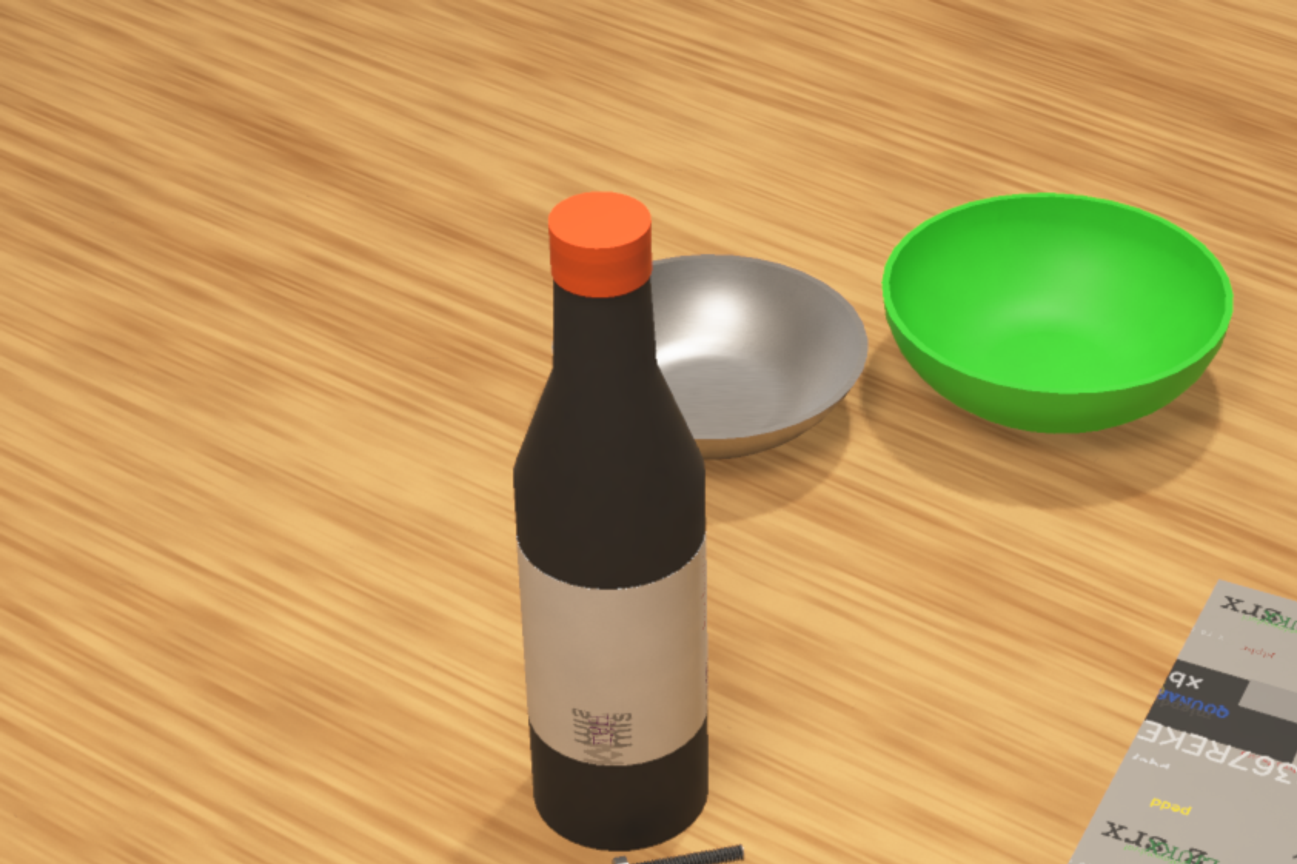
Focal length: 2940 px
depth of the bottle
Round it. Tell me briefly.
Approximately 90 centimeters.
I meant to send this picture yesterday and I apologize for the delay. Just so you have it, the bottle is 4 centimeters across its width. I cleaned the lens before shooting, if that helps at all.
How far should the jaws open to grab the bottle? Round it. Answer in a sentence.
The answer is 4 centimeters.
